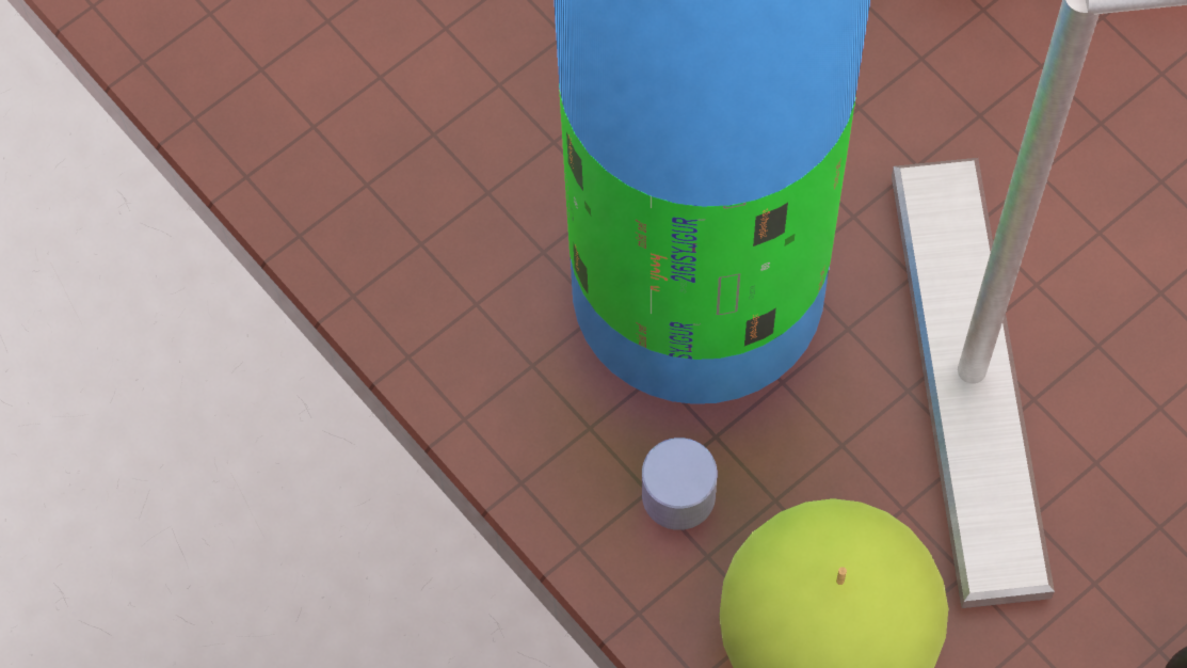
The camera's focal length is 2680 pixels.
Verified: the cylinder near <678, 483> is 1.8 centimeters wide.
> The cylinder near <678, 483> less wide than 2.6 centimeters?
yes
